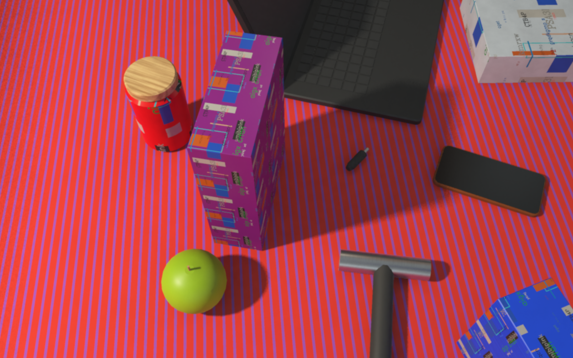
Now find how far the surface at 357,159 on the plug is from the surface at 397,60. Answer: 19.9 centimeters
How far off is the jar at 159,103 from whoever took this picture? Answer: 69.9 centimeters
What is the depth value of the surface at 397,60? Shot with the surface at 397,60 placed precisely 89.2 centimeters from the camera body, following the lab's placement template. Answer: 89.2 centimeters
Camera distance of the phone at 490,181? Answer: 77.7 centimeters
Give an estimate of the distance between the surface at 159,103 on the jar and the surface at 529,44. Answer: 56 centimeters
